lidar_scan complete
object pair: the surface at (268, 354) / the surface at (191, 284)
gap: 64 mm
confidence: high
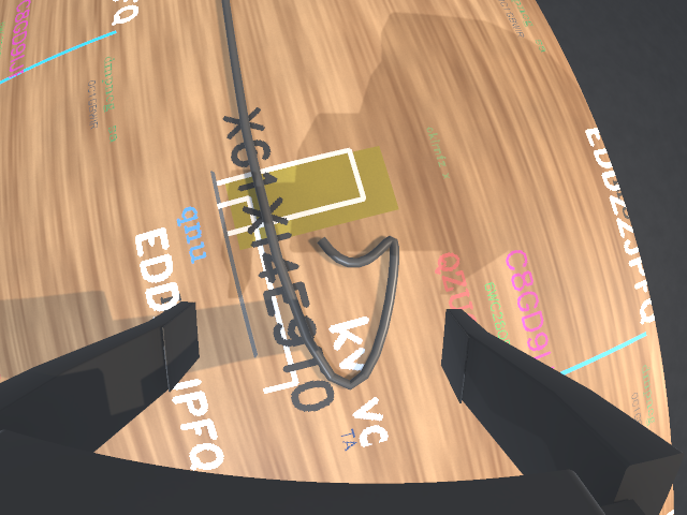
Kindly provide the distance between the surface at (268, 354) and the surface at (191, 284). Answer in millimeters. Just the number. 64
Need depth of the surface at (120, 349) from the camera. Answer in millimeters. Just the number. 134
